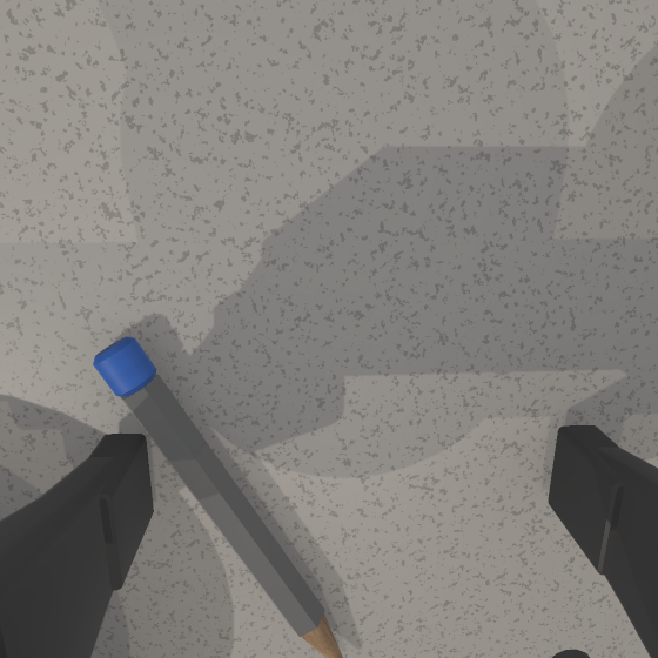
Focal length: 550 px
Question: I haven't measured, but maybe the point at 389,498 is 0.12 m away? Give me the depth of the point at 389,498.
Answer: 0.115 m, roughly.

